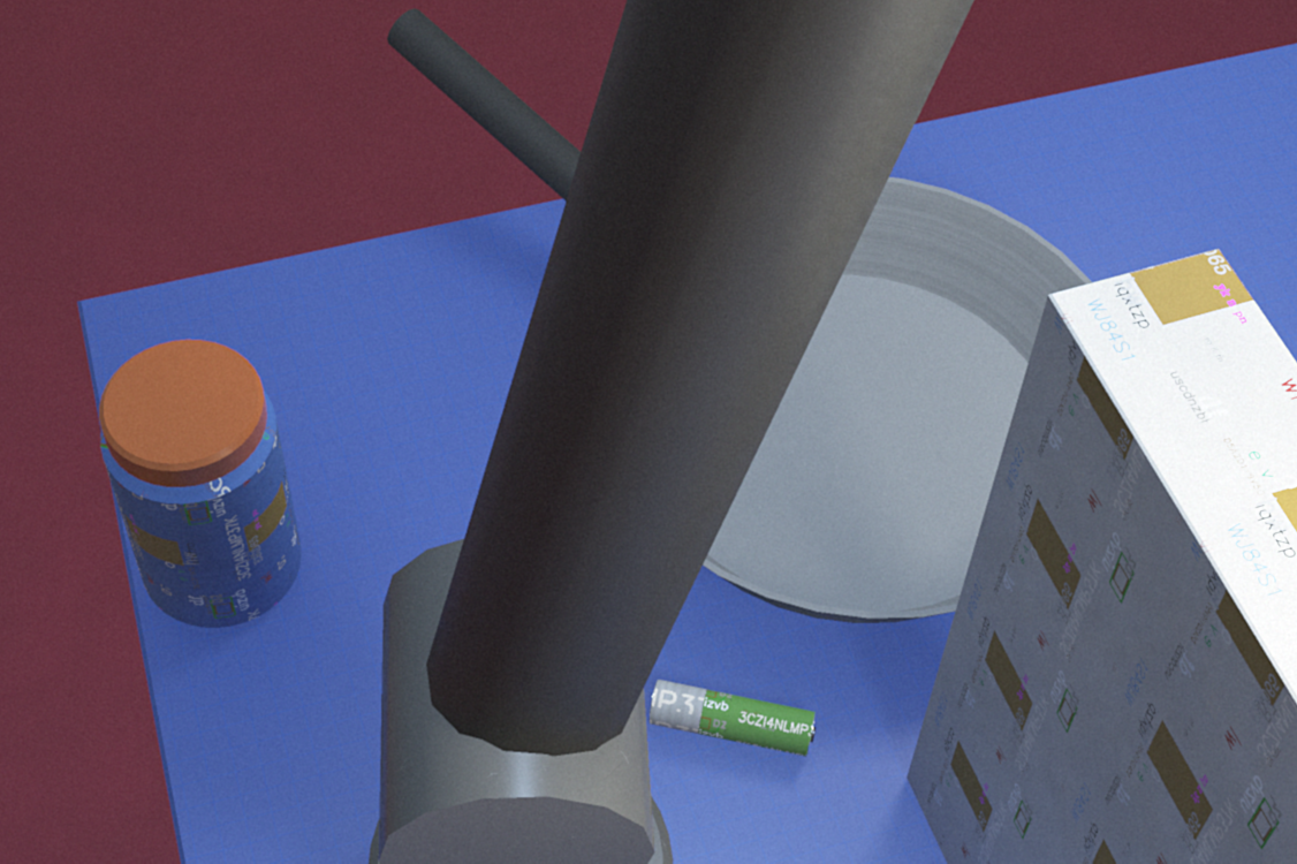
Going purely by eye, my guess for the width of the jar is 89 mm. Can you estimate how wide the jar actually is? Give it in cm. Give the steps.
Distance from the camera ≈ 80.0 cm
Opposite edges: (118, 504), (283, 462)
Size in pixels = sqrt((283 - 118)^2 + (504 - 462)^2) = 170 px
Focal length ≈ 2050 px
Physical size = distance from the camera * size in pixels / focal length = 80.0 * 170 / 2050 = 6.6 cm
